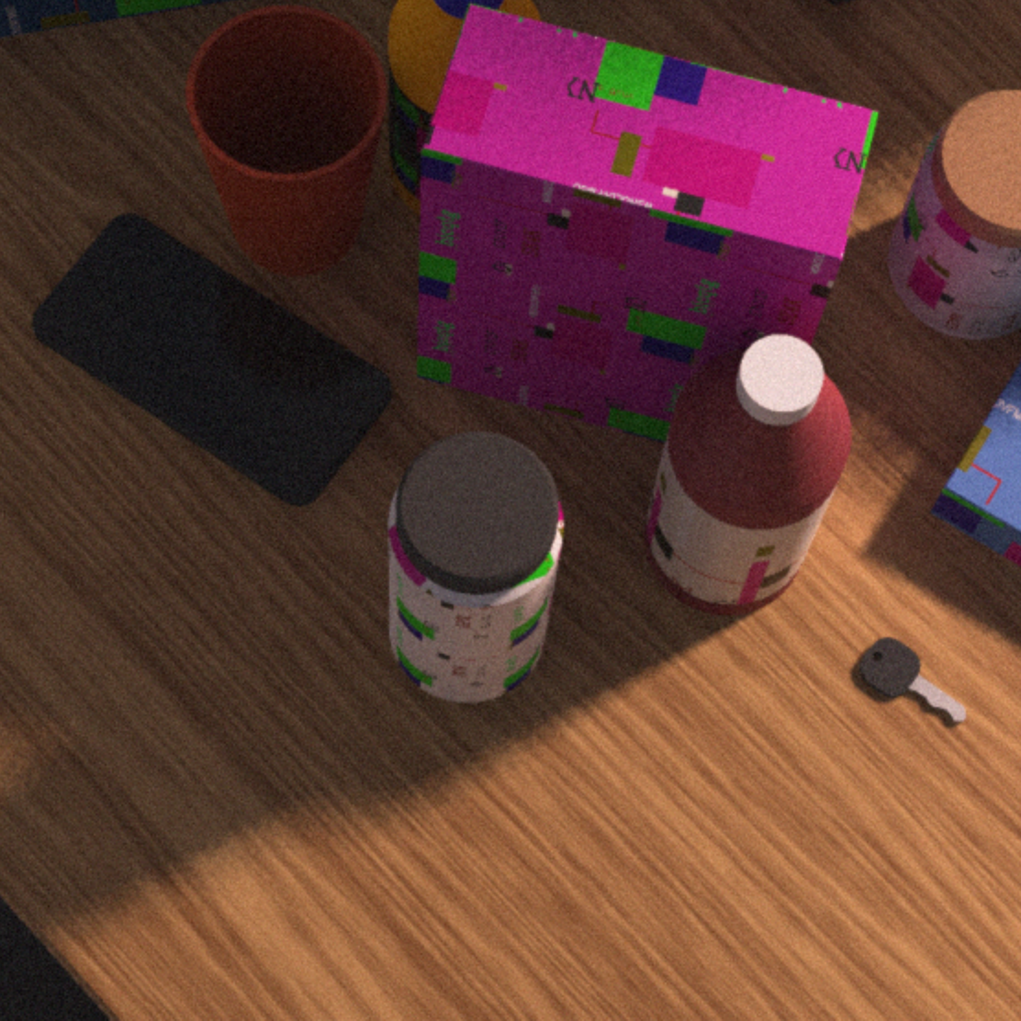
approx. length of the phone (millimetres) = 144
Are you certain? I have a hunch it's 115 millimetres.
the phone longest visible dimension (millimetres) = 144
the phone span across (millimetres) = 71
